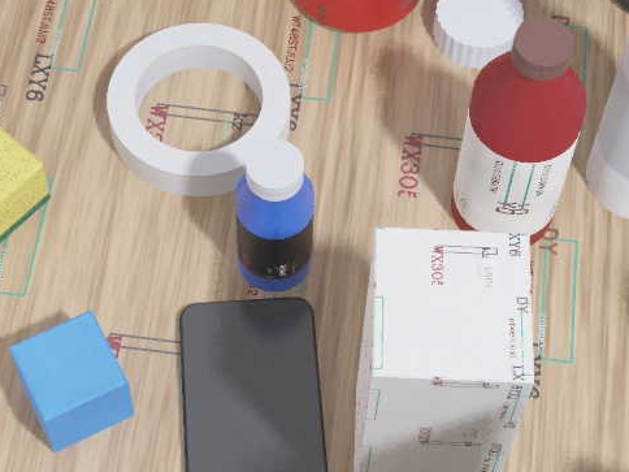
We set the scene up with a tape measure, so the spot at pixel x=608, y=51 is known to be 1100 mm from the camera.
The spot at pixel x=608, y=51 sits 1100 mm from the camera.
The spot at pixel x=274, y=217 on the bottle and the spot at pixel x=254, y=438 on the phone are 133 mm apart.
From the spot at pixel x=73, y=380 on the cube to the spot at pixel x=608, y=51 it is 444 mm.
